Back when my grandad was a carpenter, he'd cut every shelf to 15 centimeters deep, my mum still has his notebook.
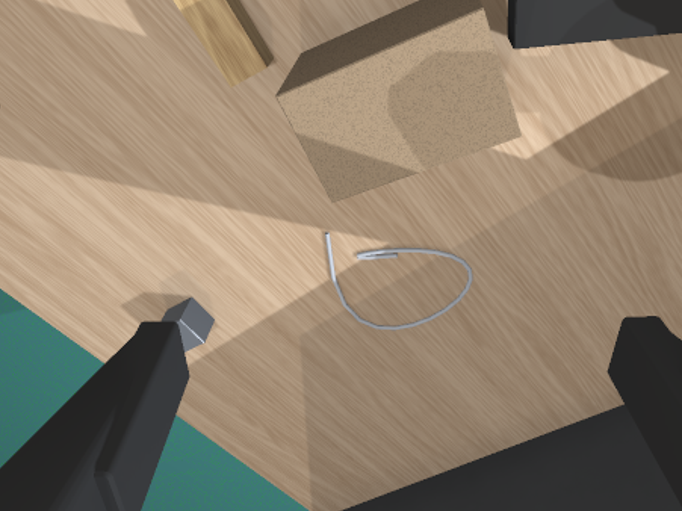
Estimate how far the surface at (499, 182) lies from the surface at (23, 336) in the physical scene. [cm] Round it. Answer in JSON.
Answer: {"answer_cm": 154}
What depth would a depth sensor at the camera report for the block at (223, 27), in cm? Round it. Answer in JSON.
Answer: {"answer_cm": 33}
